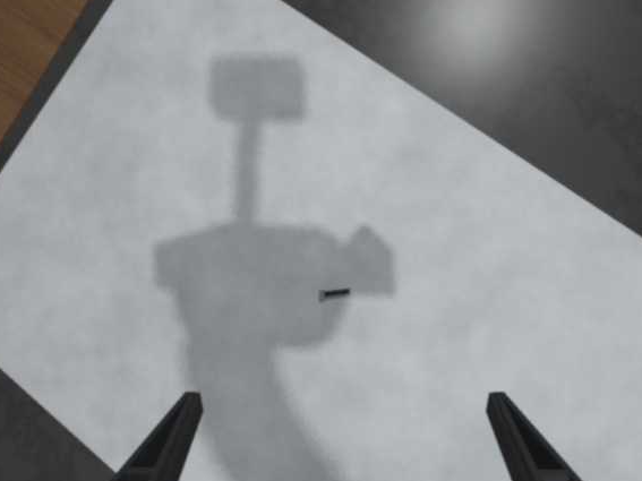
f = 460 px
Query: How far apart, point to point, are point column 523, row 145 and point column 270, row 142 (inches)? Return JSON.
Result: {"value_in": 8.1}
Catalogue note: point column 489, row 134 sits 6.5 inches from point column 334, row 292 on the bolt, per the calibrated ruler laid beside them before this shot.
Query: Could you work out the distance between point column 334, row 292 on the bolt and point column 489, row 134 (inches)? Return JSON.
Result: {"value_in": 6.5}
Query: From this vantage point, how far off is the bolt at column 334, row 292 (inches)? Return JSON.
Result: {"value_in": 13.6}
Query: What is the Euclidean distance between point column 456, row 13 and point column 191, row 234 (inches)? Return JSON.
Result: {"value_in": 10.5}
